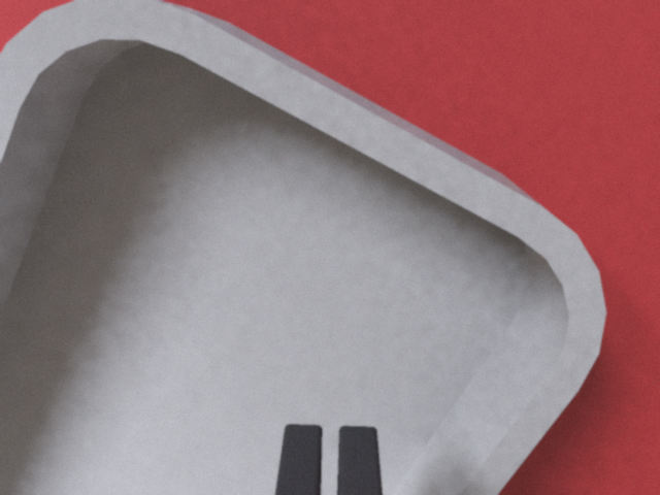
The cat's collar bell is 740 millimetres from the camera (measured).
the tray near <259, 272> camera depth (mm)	142
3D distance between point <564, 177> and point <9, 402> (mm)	150
